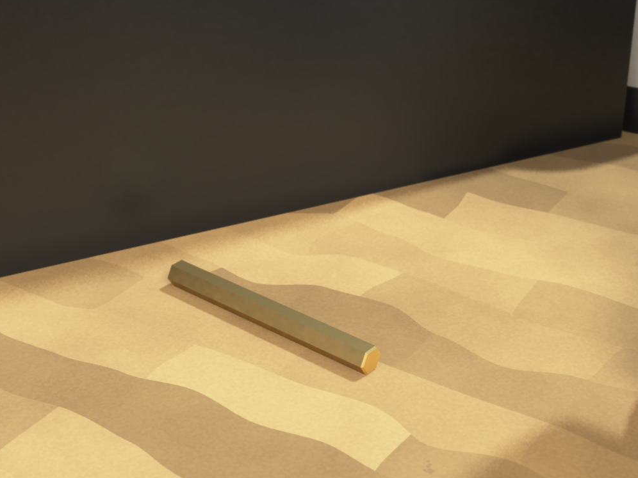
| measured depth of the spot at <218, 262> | 29.4 centimeters |
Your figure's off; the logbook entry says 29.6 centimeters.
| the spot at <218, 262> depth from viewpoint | 29.6 centimeters |
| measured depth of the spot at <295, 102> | 30.5 centimeters |
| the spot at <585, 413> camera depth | 23.7 centimeters |
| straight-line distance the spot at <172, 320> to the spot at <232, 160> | 5.4 centimeters |
